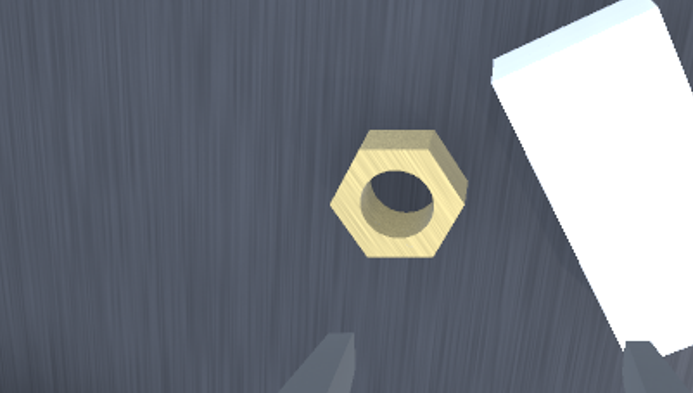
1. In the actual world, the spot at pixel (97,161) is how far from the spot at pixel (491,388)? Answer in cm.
16.7 centimeters
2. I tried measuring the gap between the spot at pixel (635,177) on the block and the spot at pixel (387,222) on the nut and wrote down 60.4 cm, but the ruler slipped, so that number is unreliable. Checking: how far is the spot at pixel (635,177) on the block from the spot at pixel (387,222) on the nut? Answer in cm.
8.7 centimeters
